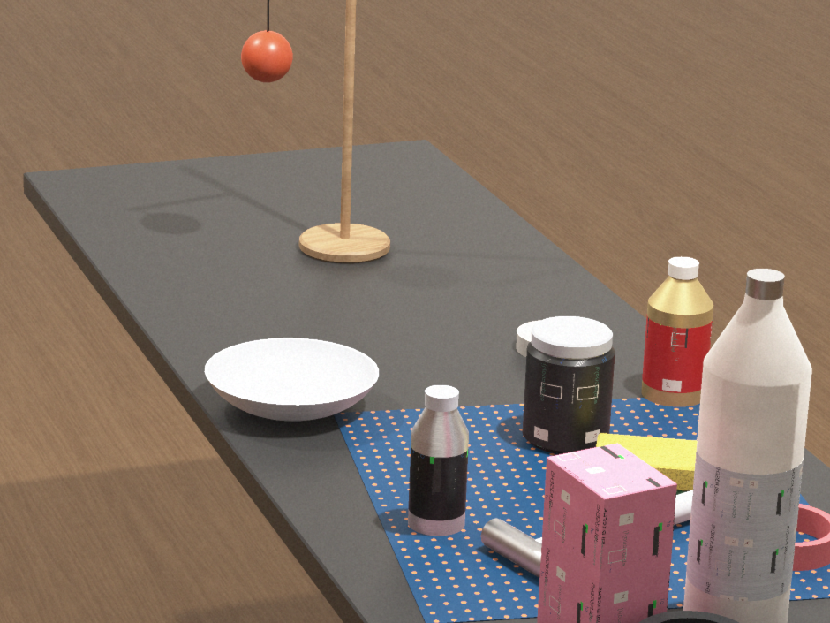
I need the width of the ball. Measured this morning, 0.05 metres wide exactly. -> 0.05 metres
